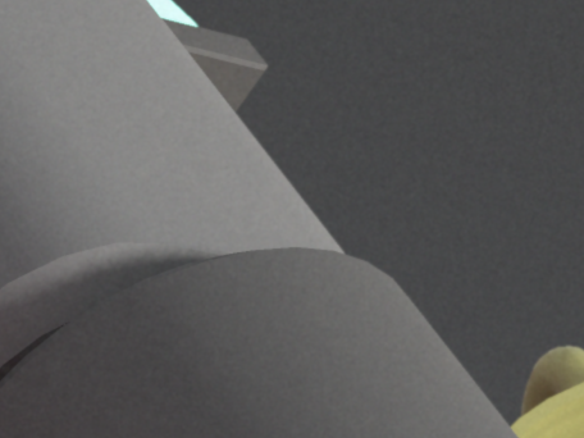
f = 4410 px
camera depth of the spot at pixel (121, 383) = 41.4 cm
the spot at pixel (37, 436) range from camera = 41.5 cm
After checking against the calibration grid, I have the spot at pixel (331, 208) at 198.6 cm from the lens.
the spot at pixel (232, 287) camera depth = 42 cm
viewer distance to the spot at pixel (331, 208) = 198.6 cm
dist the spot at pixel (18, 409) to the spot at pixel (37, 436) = 0.4 cm
